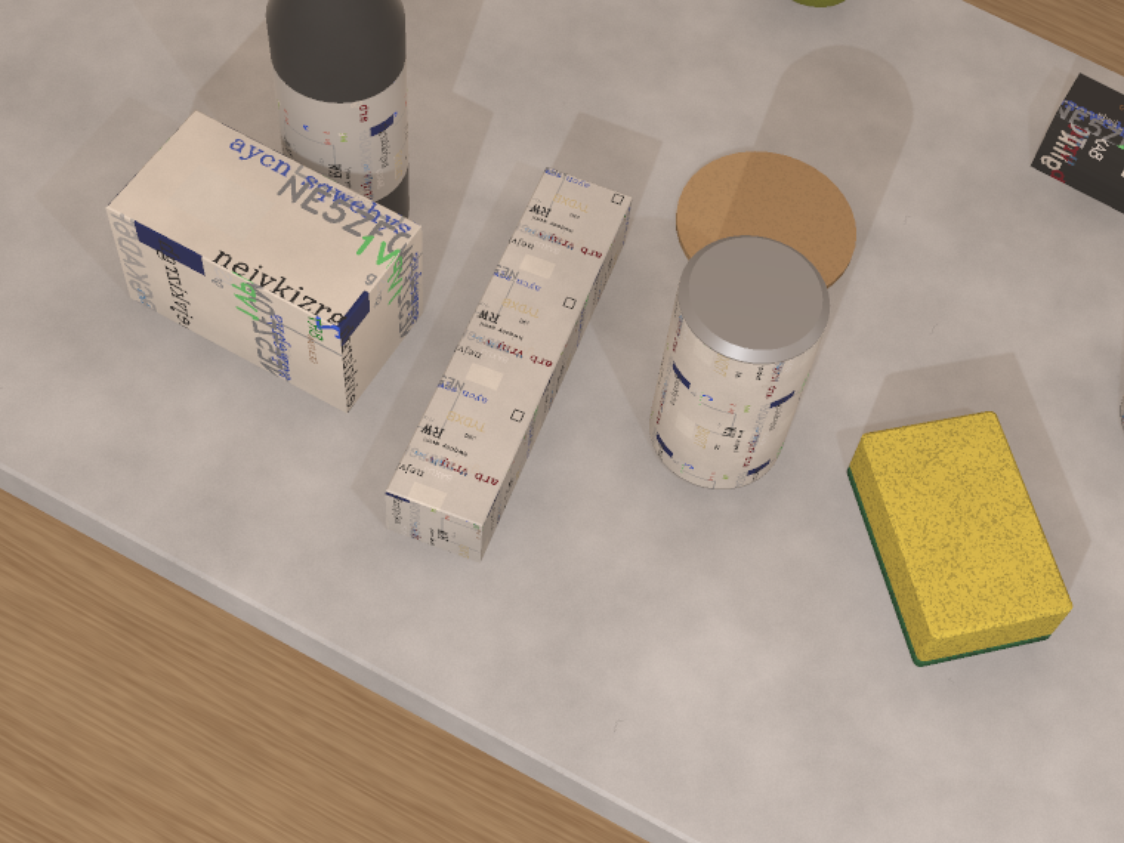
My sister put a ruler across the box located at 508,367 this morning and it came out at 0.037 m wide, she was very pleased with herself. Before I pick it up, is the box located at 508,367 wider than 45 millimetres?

no

